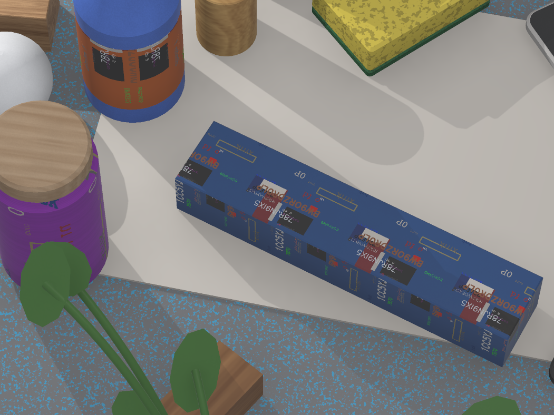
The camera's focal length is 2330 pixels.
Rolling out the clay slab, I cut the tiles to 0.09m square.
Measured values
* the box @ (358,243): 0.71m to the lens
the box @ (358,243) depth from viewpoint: 0.71m
